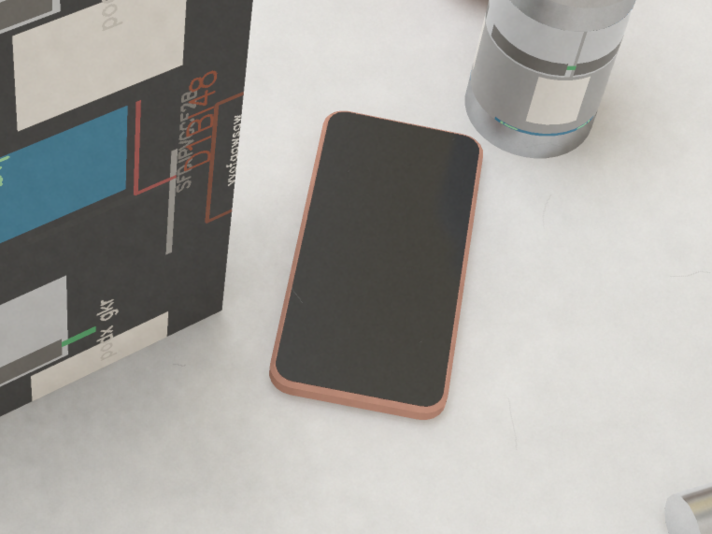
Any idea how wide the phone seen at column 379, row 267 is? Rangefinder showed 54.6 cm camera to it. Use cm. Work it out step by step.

Depth = 54.6 cm (as stated)
Endpoints: (296, 248), (463, 281)
Span in the image = sqrt((463 - 296)**2 + (281 - 248)**2) = 170 px
Focal length ~ 1770 px
Actual span = depth * span in the image / focal length = 54.6 * 170 / 1770 = 5.2 cm
